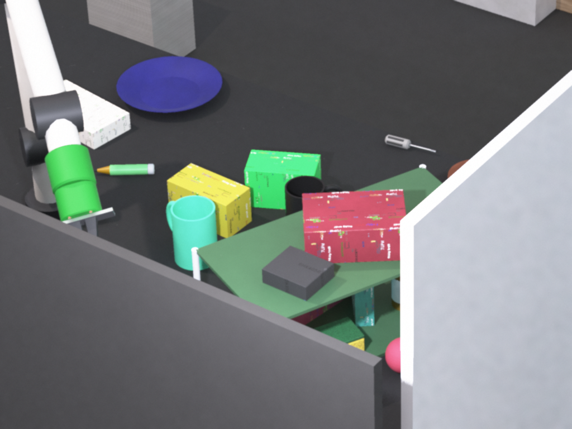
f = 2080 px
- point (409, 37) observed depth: 5.86 metres
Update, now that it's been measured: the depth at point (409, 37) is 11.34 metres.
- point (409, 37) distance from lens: 11.34 metres
